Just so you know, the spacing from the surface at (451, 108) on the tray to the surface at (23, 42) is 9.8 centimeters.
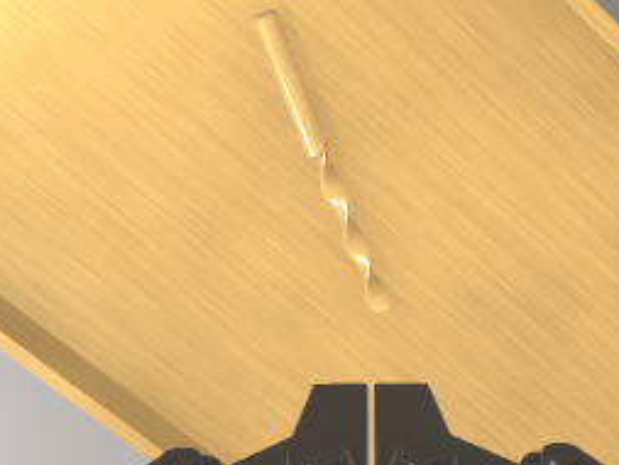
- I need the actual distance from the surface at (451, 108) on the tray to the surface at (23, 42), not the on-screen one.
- 9.8 centimeters
